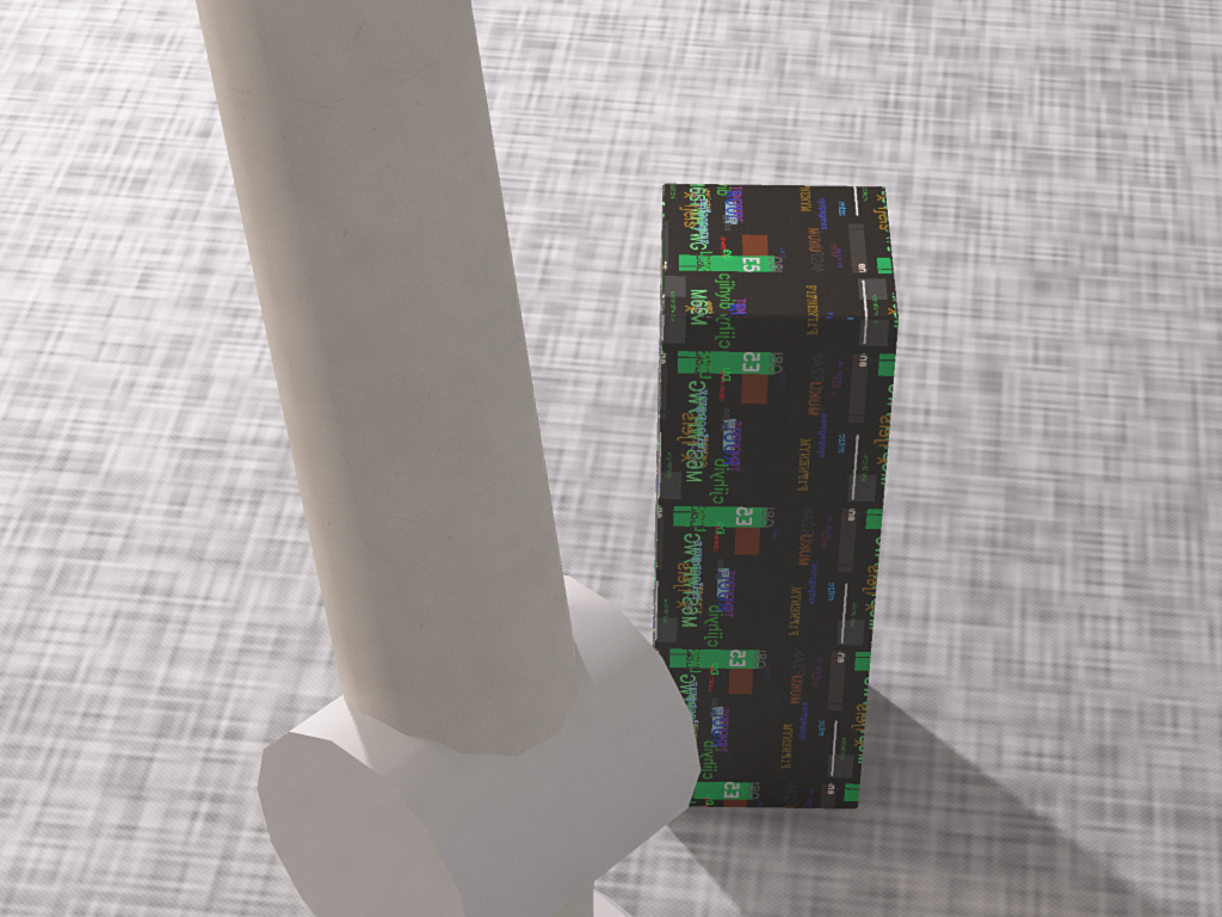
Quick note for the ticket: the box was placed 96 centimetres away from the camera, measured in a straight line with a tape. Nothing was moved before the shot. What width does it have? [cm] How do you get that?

Depth ≈ 96.0 cm (your figure)
Endpoints: (655, 493), (883, 498)
Size in the image = √((883 - 655)² + (498 - 493)²) = 228 px
Focal length ≈ 3000 px
Real size = depth × size in the image / focal length = 96.0 × 228 / 3000 = 7.3 cm
